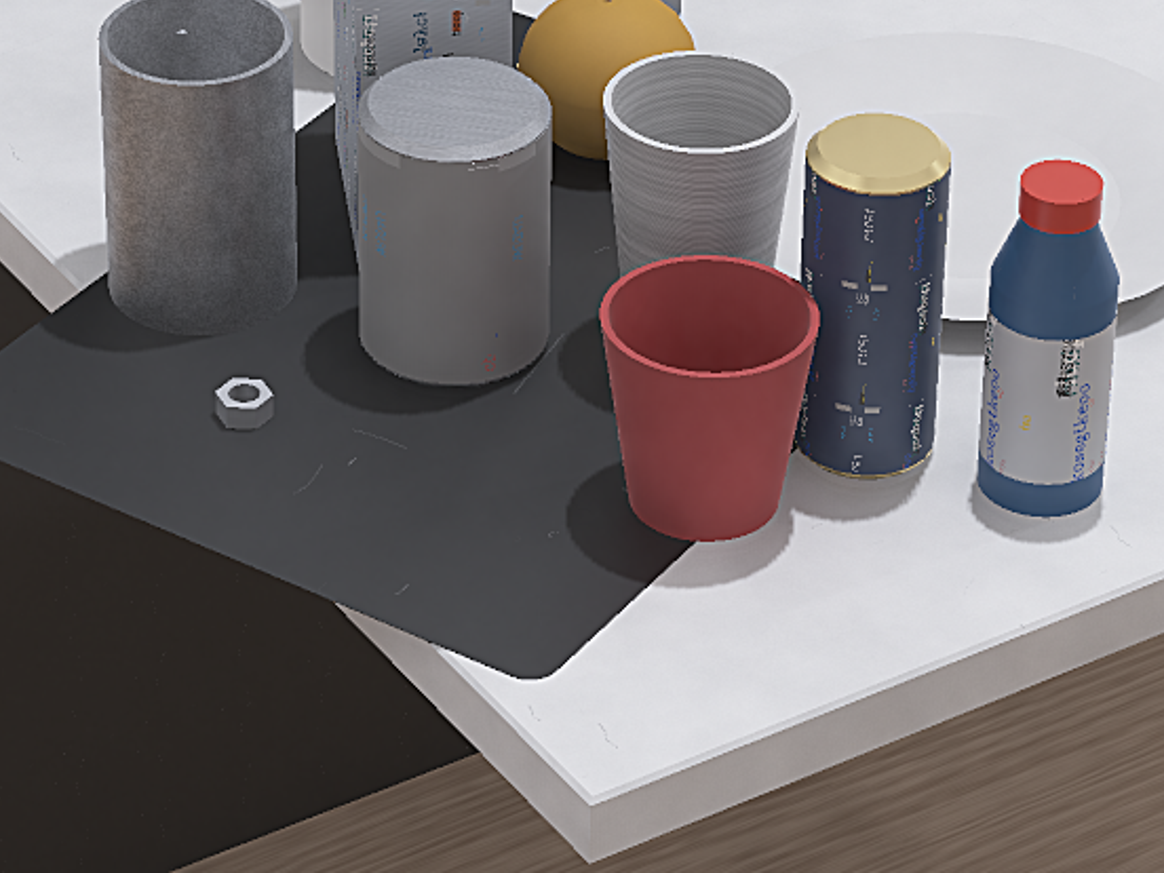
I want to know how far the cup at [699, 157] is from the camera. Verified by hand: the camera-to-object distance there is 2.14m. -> You said it's 2.14m.
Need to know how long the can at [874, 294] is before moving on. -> 0.16m end to end.
